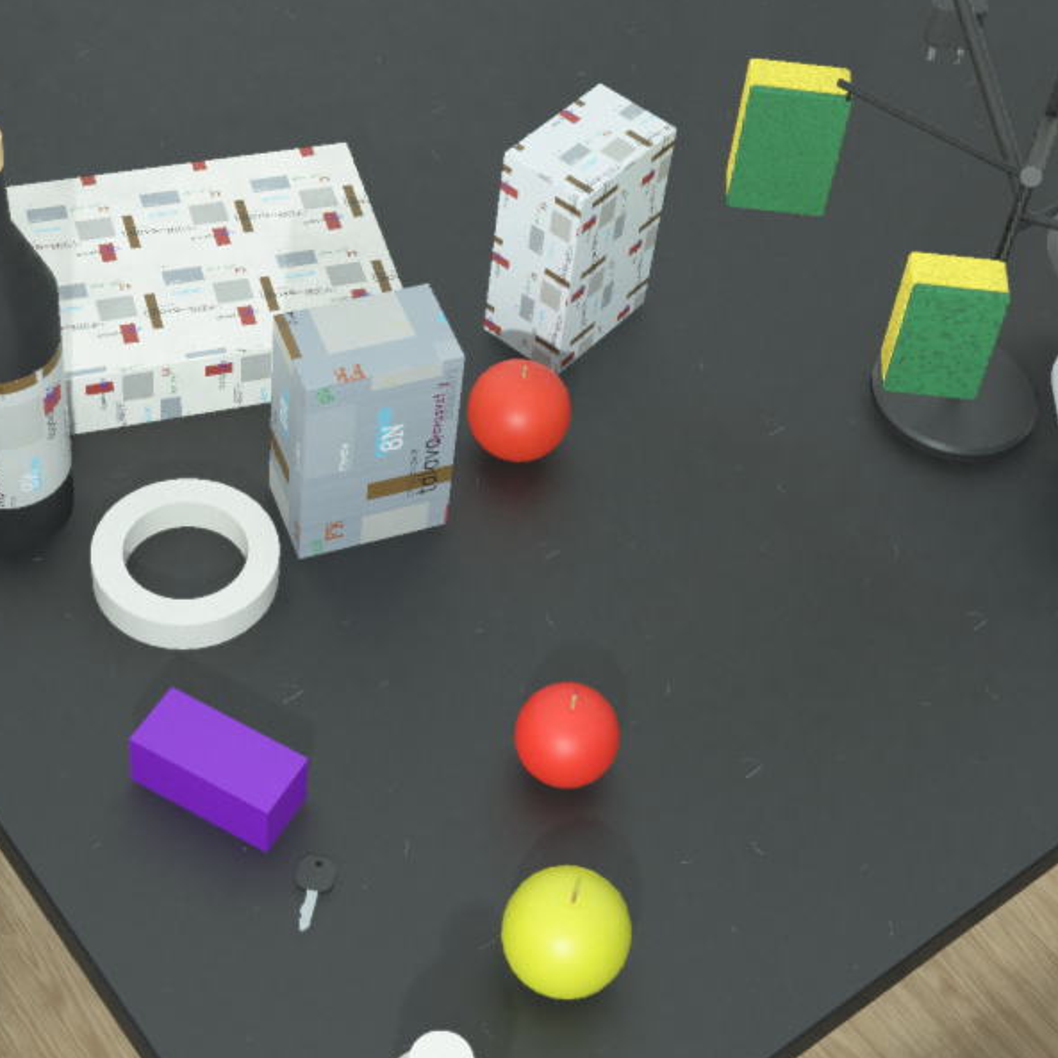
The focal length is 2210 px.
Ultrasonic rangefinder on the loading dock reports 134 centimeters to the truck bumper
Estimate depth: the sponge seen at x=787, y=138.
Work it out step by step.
Real span ≈ 6.6 cm
Opposite edges: (736, 127), (839, 147)
Span in pixels = √((839 - 736)² + (147 - 127)²) = 105 px
Depth = focal length · real span / span in pixels = 2210 · 6.6 / 105 = 138.9 cm
